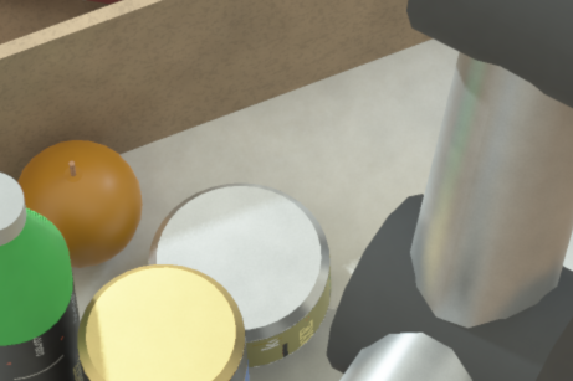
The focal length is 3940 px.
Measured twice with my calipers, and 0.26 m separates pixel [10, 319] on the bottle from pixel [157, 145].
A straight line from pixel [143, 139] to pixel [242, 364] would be 0.24 m long.
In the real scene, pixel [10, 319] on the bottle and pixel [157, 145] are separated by 0.26 m, point to point.
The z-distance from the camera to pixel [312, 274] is 2.19 m.
